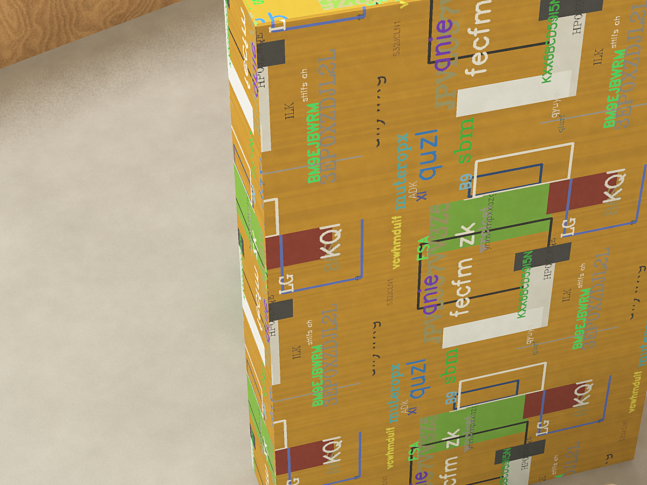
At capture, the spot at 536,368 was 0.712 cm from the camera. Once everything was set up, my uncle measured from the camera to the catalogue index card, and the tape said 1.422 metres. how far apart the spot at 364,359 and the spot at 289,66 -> About 0.171 metres
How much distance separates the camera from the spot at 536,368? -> About 0.712 metres, going by the photo. Is 0.712 cm a typo?
